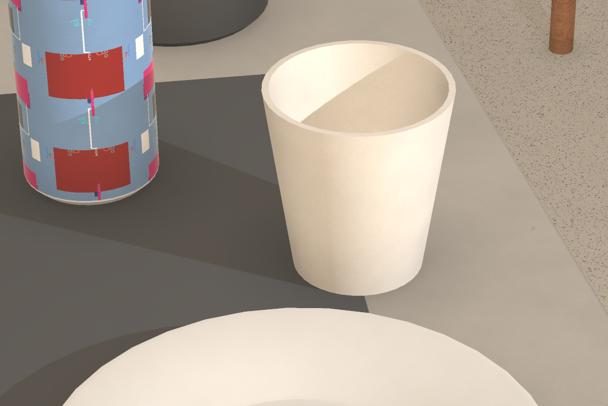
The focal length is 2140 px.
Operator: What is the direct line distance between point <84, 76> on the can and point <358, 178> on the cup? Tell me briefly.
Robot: Between point <84, 76> on the can and point <358, 178> on the cup, the distance is 149 mm.
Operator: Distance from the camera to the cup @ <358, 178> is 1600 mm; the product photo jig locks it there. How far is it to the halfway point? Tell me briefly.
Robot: It works out to 800 mm.
